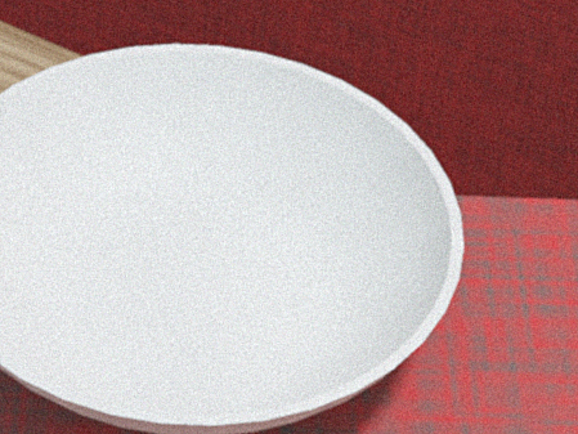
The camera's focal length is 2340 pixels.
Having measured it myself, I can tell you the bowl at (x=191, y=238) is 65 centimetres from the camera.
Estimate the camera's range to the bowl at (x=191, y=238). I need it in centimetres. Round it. I'll go with the given 65 centimetres.
